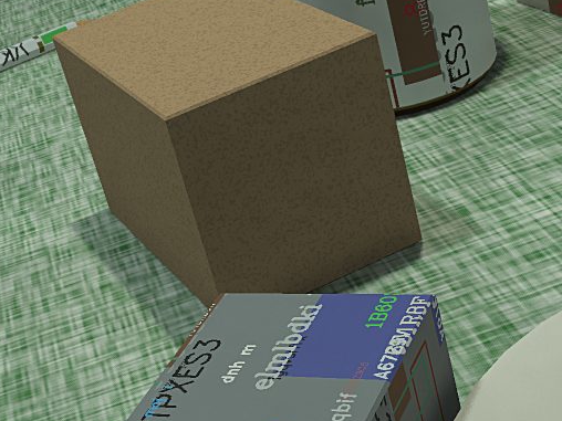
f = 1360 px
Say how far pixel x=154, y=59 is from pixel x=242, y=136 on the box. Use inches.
~2 in.
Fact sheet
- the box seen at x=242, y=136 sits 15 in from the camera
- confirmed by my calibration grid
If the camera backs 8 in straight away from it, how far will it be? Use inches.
23 in.
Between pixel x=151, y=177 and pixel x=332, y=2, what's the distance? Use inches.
~4.5 in.
